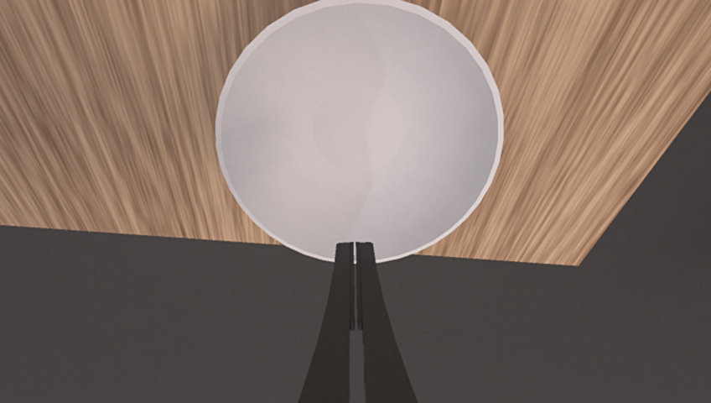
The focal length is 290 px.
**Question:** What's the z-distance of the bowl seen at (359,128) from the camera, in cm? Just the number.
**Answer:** 21.6

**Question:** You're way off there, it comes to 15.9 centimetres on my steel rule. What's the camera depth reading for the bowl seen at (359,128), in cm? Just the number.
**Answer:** 15.9

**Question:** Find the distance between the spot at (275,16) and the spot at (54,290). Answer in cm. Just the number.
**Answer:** 151.2

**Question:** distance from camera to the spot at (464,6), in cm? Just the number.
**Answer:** 13.1

